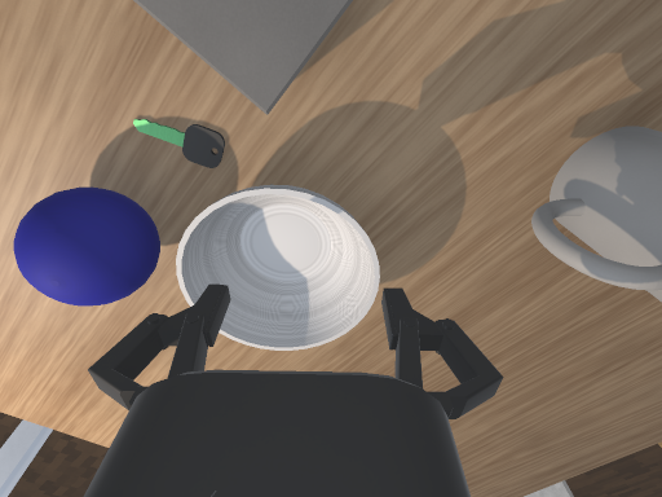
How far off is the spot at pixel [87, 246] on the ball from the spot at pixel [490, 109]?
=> About 223 millimeters.
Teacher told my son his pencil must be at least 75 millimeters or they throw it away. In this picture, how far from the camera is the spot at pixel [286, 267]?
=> Somewhere near 237 millimeters.
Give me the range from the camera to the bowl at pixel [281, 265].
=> 236 millimeters or so.
